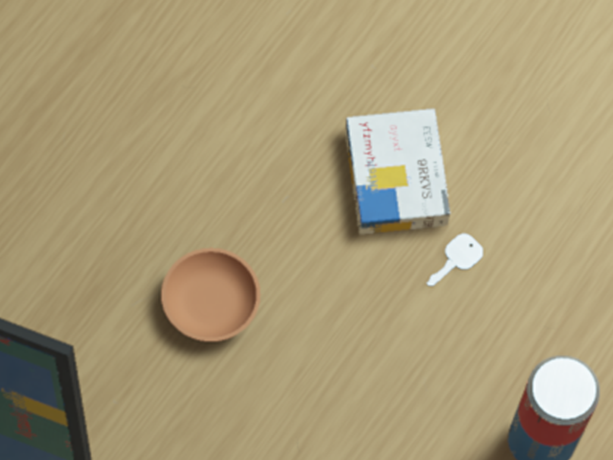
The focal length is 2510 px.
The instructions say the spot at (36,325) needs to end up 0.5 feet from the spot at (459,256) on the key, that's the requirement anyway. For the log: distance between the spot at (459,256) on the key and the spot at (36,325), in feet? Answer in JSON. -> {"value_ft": 1.1}
